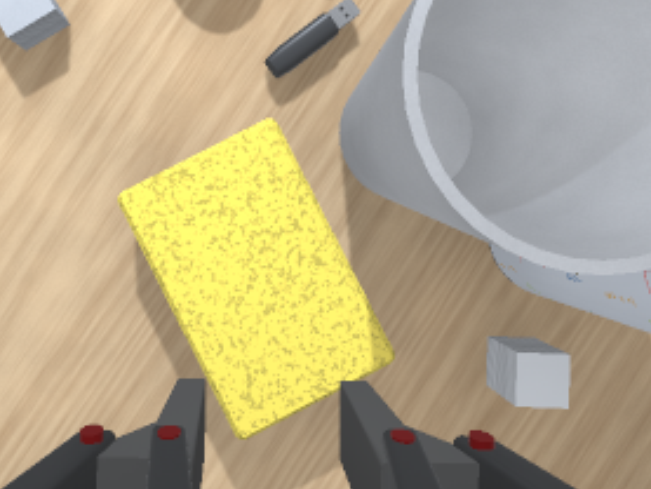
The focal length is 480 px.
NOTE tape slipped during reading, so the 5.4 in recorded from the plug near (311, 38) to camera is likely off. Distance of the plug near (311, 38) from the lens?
It's about 7.2 in away.
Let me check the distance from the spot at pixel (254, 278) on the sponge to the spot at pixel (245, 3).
roughly 4.5 in
